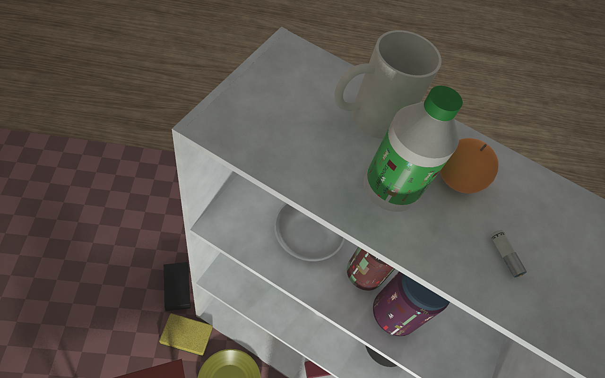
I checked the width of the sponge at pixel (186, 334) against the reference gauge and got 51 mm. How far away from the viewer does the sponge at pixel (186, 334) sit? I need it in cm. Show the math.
Physical size = 5.1 cm (from the question)
Edges: (181, 349), (190, 319)
Apparent size = √((190 − 181)² + (349 − 319)²) = 31 px
Focal length ≈ 450 px
Distance = focal length × physical size / apparent size = 450 × 5.1 / 31 = 74.0 cm
